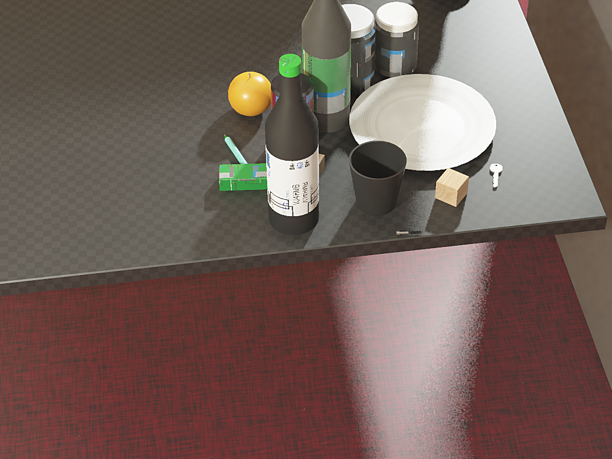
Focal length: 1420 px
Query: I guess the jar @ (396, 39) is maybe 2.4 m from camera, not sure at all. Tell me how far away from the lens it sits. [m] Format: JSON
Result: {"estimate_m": 2.31}
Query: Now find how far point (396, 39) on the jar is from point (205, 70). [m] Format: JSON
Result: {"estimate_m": 0.33}
